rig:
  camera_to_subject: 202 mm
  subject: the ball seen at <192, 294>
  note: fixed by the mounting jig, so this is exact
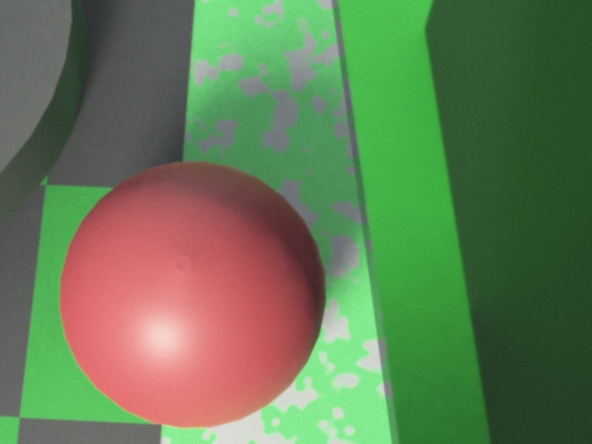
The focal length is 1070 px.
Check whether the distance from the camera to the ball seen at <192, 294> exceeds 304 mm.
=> no
